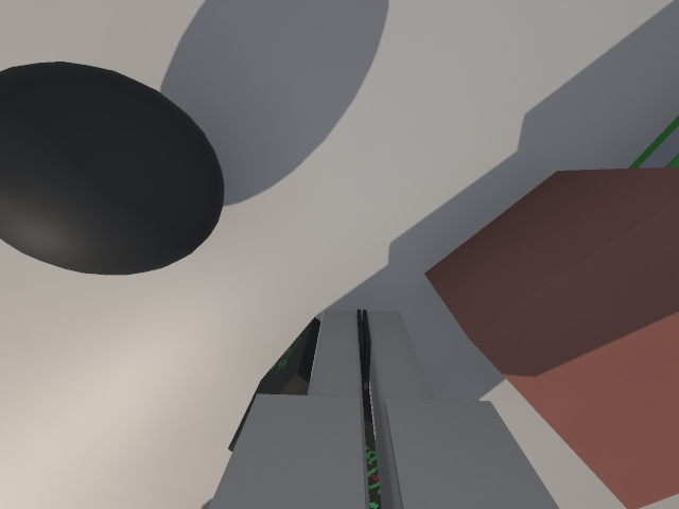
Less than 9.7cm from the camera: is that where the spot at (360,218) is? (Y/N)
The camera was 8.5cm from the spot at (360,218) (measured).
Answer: Y.
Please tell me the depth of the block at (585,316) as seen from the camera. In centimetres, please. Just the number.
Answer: 5
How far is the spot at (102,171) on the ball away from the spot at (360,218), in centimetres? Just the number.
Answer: 6.4
